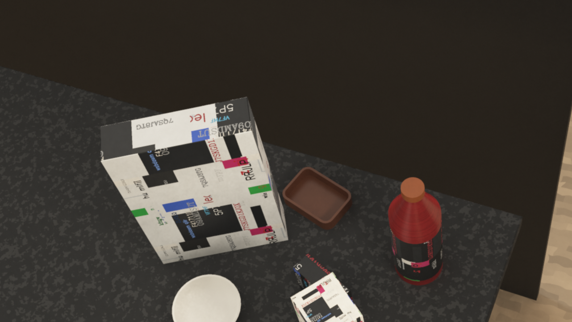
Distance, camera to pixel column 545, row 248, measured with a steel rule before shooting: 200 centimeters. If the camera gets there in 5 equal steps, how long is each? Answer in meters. It works out to 0.4 meters.
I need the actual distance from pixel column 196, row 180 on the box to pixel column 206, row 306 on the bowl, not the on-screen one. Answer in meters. 0.23 meters
